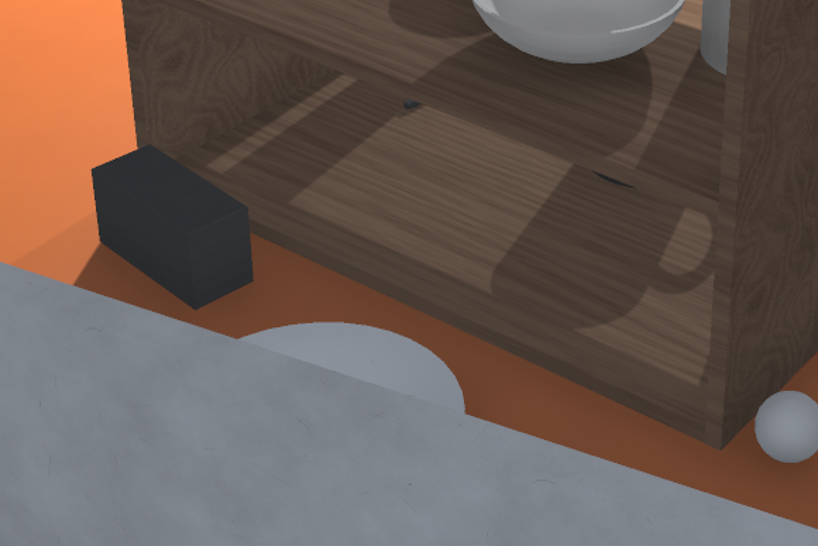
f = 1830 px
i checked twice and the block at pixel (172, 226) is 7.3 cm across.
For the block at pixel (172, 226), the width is 7.3 cm.
